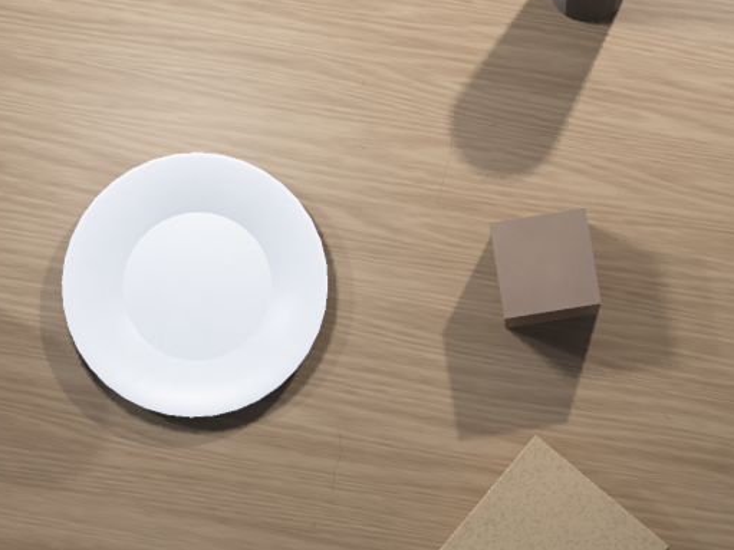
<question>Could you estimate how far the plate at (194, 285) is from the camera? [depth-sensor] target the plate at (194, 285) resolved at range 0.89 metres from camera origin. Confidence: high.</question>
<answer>0.89 metres</answer>
